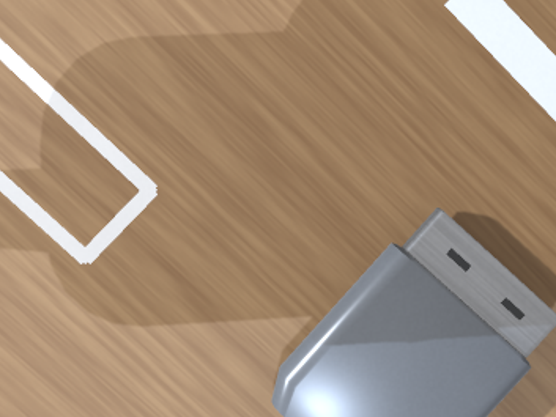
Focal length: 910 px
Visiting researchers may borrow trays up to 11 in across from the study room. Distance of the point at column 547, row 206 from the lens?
approx. 7.1 in
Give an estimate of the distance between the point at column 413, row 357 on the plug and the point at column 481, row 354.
approx. 0.5 in
